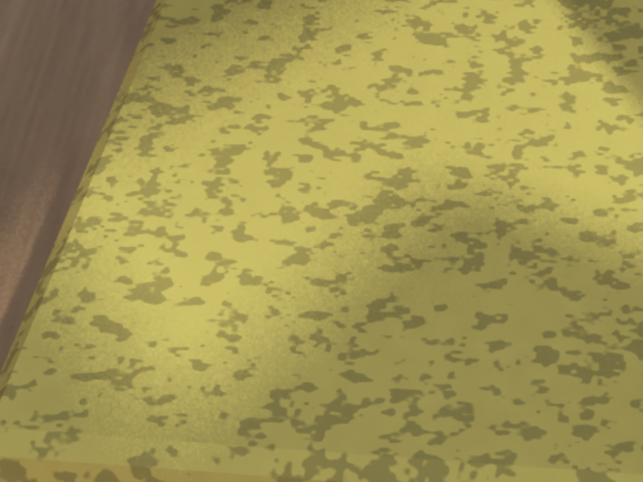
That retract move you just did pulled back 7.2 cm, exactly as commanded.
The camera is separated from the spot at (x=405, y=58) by 38.4 cm.
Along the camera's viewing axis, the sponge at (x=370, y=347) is 33.1 cm out.
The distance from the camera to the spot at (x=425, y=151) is 36.5 cm.
